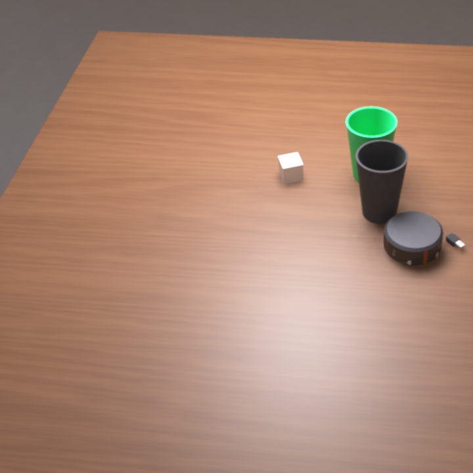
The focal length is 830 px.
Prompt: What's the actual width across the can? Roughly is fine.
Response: 0.08 metres

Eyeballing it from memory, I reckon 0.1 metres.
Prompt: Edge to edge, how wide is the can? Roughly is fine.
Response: 0.08 metres

